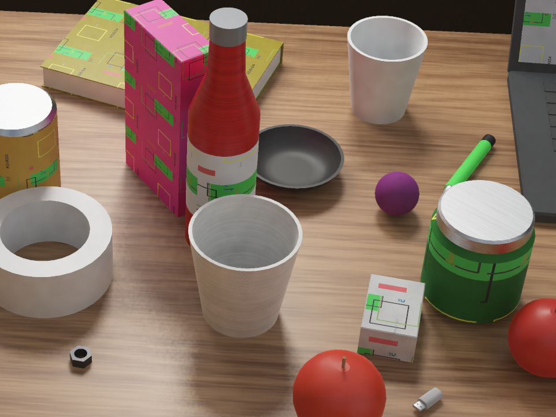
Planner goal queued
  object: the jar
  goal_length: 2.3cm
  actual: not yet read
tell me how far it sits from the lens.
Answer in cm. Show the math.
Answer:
Physical span ≈ 11.9 cm
Endpoints: (462, 321), (493, 182)
Span in pixels = √((493 − 462)² + (321 − 182)²) = 142 px
Focal length ≈ 1410 px
Distance from the camera = focal length × physical span / span in pixels = 1410 × 11.9 / 142 = 118.2 cm
